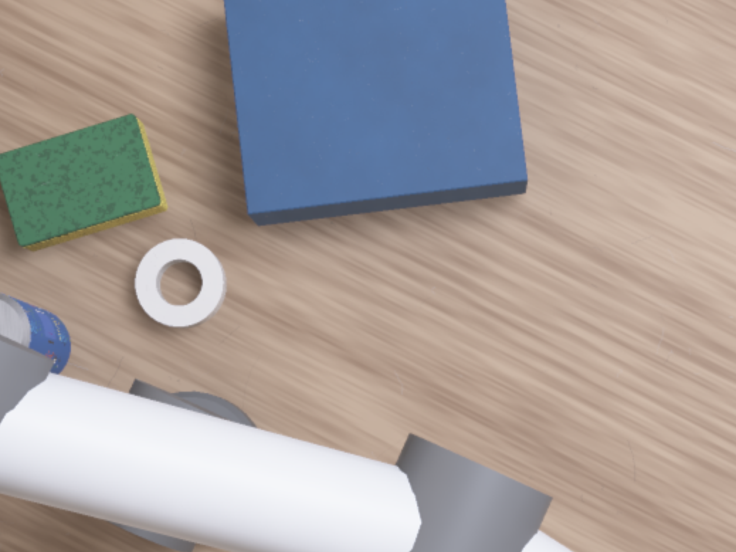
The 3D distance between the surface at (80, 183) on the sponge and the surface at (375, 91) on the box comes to 8.3 inches.
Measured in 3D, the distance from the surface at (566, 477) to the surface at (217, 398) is 9.5 inches.
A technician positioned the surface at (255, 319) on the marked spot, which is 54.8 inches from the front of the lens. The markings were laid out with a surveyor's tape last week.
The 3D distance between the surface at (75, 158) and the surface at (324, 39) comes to 7.4 inches.
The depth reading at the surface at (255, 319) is 54.8 inches.
